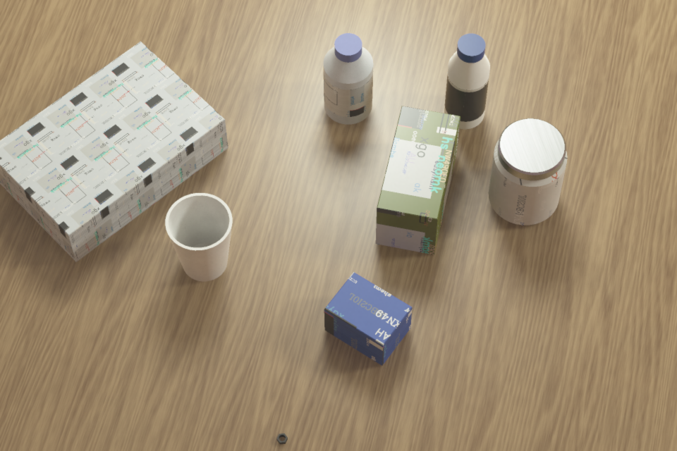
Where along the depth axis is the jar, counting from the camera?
It's 171 centimetres away.
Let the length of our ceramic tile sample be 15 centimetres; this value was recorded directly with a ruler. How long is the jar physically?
Somewhere around 12 centimetres.
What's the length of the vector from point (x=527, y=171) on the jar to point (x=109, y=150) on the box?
~45 centimetres
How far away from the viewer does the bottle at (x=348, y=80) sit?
The camera is 180 centimetres from the bottle at (x=348, y=80).
